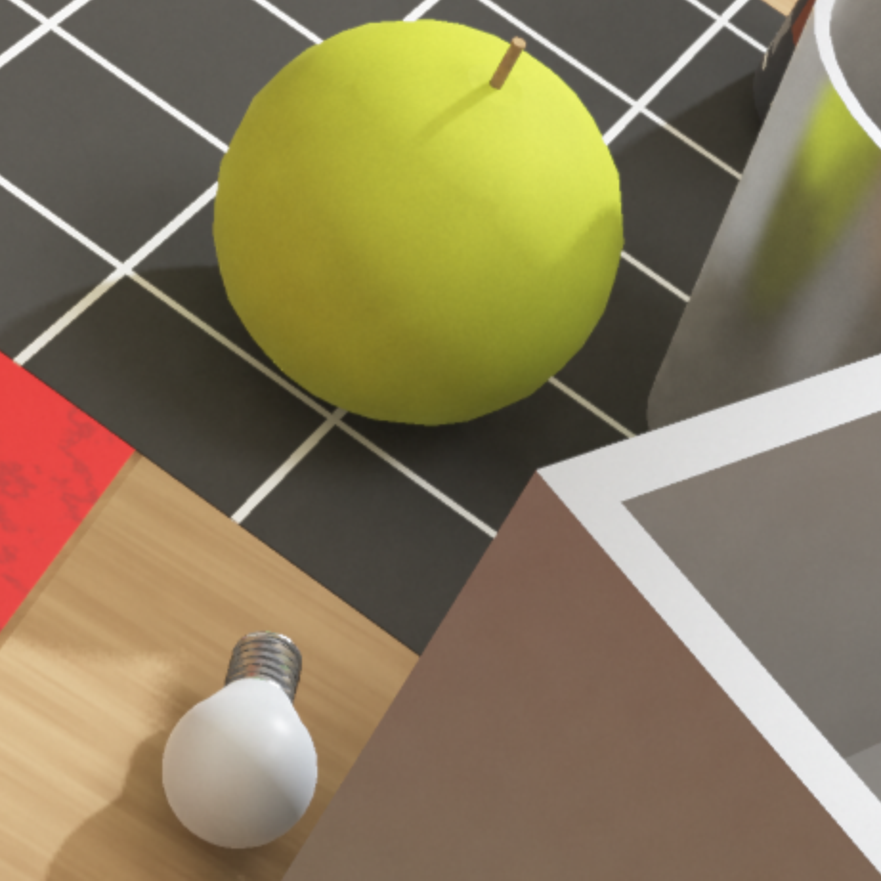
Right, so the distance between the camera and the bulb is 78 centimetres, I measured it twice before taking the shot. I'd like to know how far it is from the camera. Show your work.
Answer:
Depth ≈ 78.0 cm (from the question)
There's nothing to calculate: the depth is 78.0 cm.
